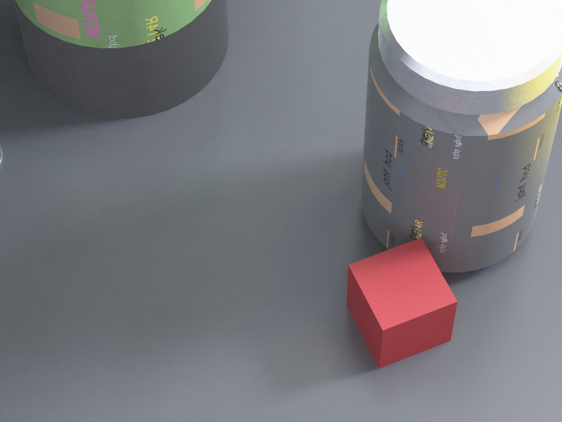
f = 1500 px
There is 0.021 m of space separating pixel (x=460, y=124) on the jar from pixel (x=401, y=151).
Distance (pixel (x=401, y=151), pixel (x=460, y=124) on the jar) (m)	0.021
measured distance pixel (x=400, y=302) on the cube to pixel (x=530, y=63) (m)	0.071
